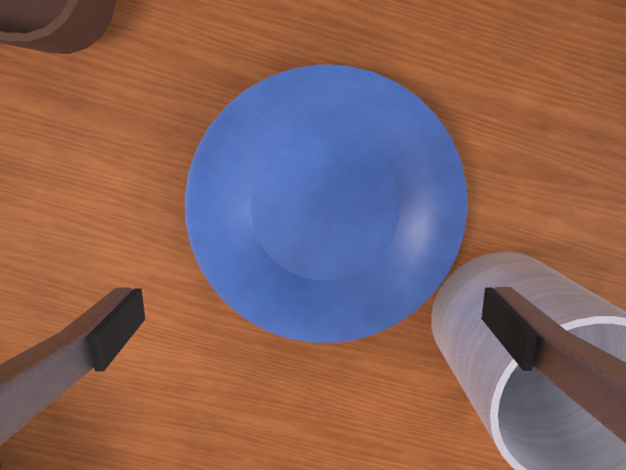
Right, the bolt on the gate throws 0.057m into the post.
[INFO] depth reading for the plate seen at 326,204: 0.229m
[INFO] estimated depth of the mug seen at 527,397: 0.232m
